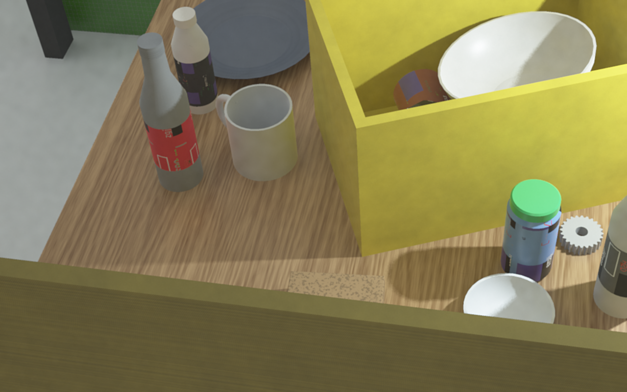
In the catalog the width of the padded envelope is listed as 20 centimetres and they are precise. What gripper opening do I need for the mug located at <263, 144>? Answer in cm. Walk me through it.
Distance ≈ 131.1 cm
Opposite edges: (229, 142), (294, 122)
Size in the image = √((294 − 229)² + (142 − 122)²) = 68 px
Focal length ≈ 1020 px
True size = distance × size in the image / focal length = 131.1 × 68 / 1020 = 8.7 cm
